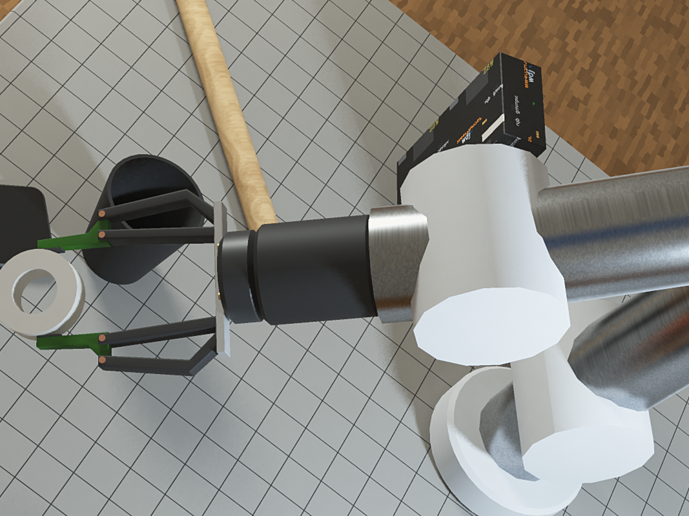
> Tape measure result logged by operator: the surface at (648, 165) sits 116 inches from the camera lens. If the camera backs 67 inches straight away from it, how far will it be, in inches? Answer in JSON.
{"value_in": 183}
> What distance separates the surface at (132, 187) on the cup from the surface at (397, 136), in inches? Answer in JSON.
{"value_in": 12.6}
